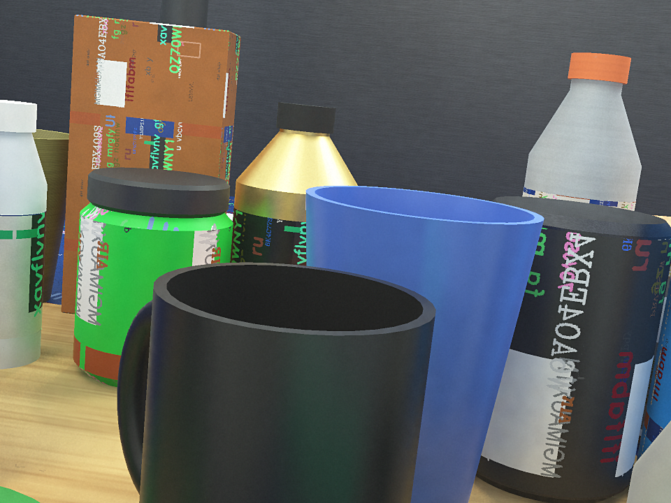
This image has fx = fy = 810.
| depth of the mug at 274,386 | 16.3 cm. |
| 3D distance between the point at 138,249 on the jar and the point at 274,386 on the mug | 21.5 cm. |
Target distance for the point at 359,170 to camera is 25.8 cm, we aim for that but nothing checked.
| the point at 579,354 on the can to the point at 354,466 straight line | 15.2 cm. |
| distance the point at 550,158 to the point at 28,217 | 25.9 cm. |
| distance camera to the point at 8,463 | 29.8 cm. |
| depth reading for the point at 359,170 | 104.6 cm. |
